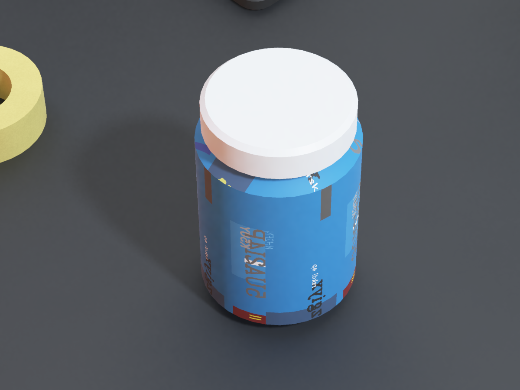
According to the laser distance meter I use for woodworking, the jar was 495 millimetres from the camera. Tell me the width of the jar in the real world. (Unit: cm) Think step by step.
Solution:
Depth ≈ 49.5 cm, as given
Endpoints: (196, 182), (360, 190)
Size in pixels = √((360 - 196)² + (190 - 182)²) = 164 px
Focal length ≈ 1590 px
Physical size = depth × size in pixels / focal length = 49.5 × 164 / 1590 = 5.1 cm
